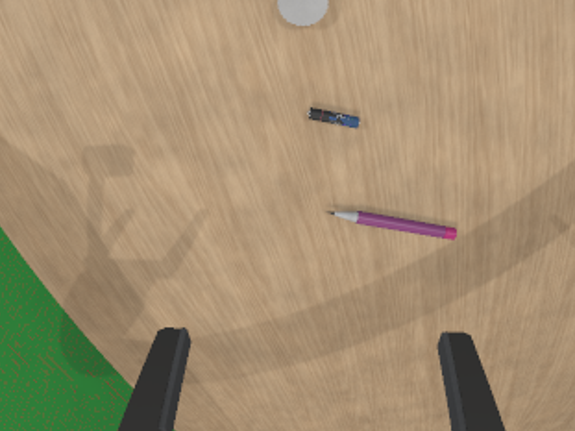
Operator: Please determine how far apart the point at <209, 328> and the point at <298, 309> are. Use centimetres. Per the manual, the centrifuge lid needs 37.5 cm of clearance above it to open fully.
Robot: 13
